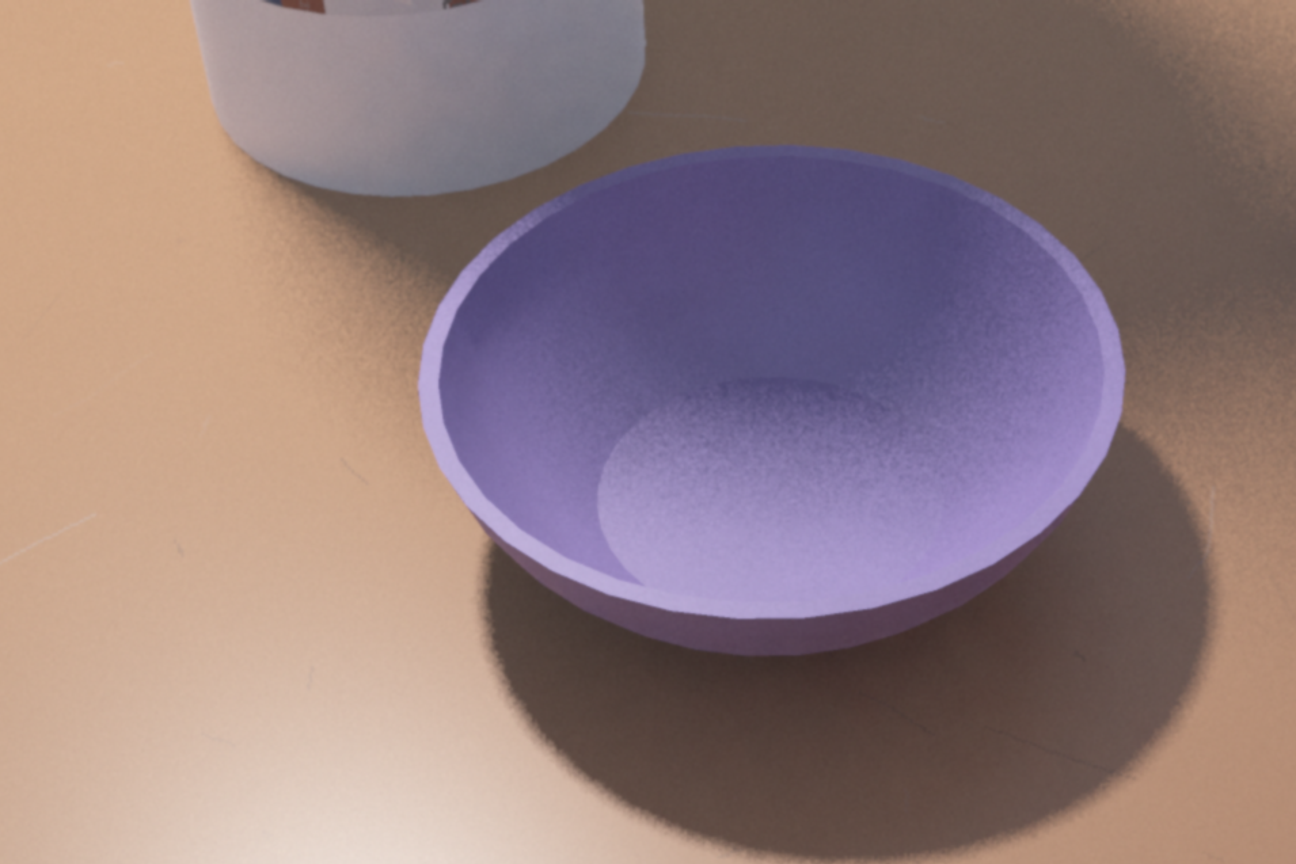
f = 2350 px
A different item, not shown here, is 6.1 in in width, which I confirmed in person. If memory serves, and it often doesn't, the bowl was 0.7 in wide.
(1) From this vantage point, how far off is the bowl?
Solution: 15.5 in.
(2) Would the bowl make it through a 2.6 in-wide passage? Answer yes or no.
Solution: No.
